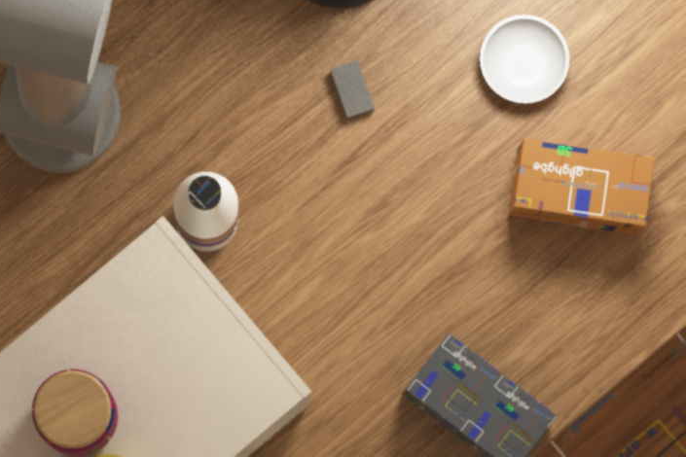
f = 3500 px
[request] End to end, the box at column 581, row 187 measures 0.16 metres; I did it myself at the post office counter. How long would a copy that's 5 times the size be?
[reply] That would be 0.8 metres.
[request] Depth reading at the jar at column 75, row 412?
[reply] The depth is 3.74 metres.
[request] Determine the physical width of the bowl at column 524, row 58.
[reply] 0.11 metres wide.
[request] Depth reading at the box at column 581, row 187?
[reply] 4.12 metres from the camera.
